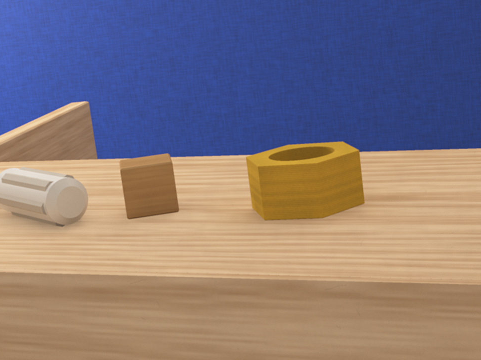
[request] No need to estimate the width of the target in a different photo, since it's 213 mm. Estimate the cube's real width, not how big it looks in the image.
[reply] 20 mm
